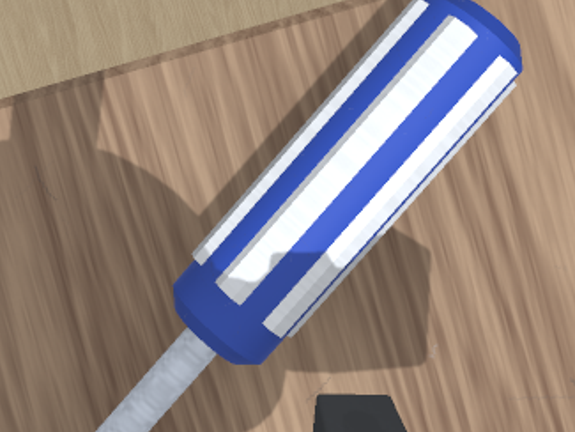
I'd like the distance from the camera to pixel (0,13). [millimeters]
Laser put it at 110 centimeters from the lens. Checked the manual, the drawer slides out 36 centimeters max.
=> 1100 millimeters
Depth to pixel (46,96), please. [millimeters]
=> approx. 201 millimeters
